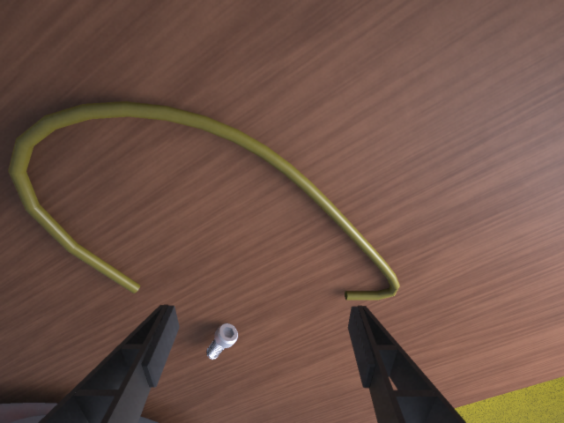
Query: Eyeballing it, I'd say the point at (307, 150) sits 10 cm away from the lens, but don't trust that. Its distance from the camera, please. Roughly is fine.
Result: 13 cm
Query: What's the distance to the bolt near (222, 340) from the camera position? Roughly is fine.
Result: 19 cm
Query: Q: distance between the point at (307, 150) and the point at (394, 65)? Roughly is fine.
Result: 5 cm
